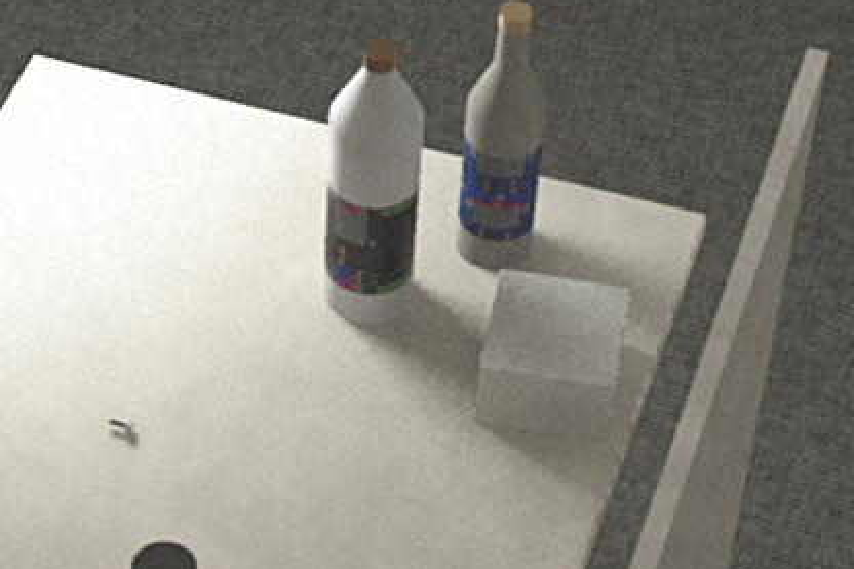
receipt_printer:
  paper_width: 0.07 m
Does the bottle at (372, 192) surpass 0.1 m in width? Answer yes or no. no
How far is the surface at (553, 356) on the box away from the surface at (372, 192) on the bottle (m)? about 0.23 m
